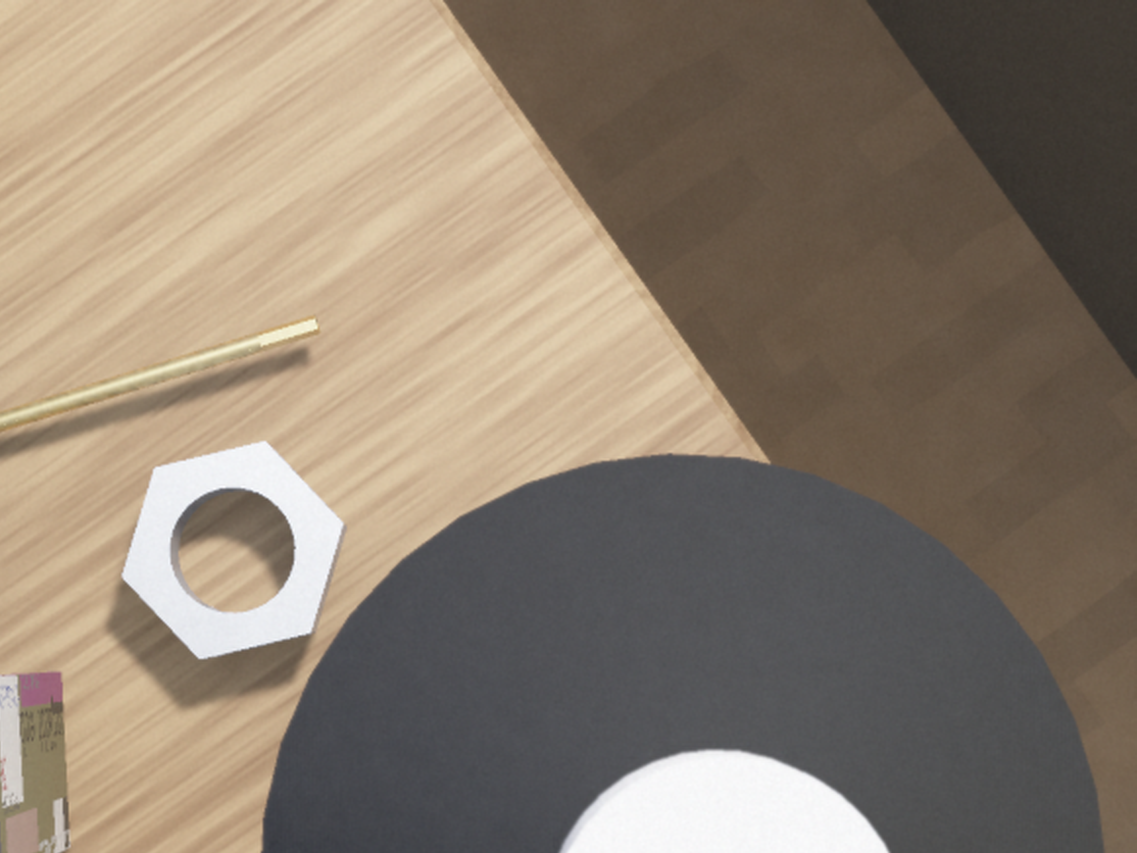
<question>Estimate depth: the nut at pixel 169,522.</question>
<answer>59.9 centimeters</answer>
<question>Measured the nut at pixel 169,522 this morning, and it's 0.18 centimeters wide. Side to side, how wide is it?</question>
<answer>It looks closer to 3.7 centimeters, so I'd double-check that 0.18 centimeters.</answer>
